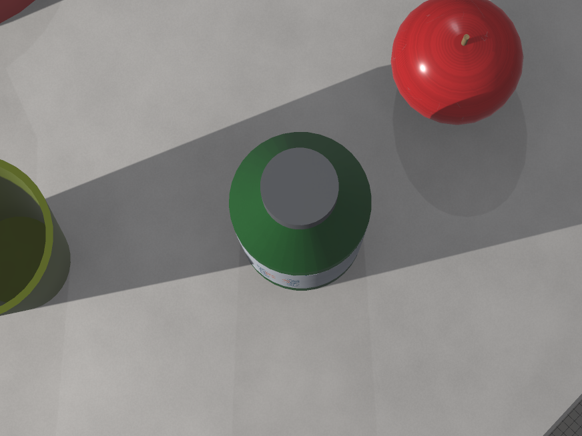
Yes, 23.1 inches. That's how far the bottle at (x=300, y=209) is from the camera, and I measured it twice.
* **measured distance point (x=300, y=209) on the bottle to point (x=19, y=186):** 6.4 inches
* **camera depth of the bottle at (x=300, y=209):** 23.1 inches
